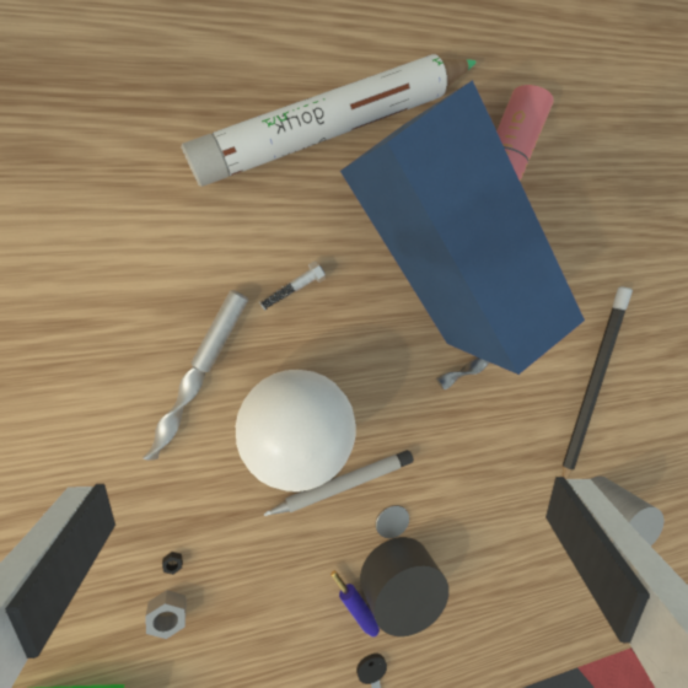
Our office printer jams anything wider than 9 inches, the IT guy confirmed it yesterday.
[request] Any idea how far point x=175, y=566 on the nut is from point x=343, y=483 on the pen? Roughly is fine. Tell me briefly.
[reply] About 4 inches apart.
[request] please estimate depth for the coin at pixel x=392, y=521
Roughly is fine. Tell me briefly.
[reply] 11 inches from the camera.
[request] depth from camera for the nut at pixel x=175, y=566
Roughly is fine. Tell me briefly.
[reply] The depth is 9 inches.
